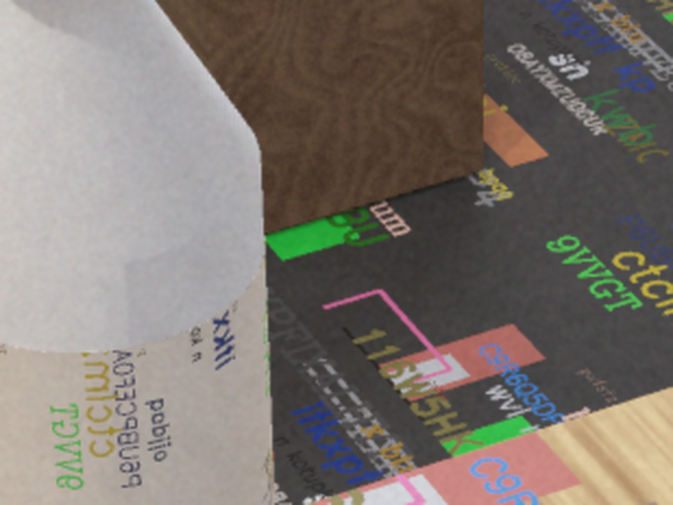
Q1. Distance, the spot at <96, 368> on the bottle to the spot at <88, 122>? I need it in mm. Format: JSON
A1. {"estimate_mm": 49}

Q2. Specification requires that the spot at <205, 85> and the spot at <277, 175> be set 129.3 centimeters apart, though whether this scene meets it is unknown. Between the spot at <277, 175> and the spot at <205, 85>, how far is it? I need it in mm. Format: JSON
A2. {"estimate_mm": 1341}

